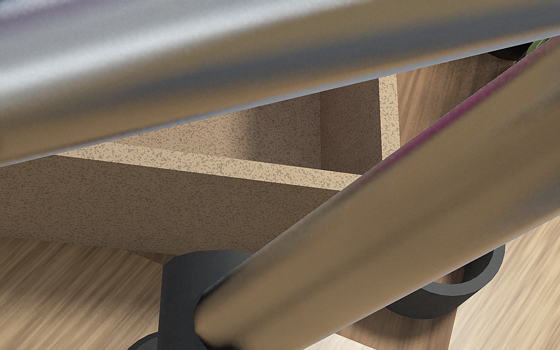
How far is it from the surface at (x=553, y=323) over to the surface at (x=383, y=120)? Just about 21.8 centimeters.
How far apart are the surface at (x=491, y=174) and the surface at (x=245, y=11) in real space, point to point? Around 12.5 centimeters, point to point.
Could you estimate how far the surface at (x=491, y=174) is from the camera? Estimated at 30.9 centimeters.
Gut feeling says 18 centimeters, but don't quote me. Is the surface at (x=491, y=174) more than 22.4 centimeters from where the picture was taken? yes
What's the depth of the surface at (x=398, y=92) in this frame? It's roughly 77.7 centimeters from the lens.
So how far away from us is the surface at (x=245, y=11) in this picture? It's roughly 21.1 centimeters from the lens.
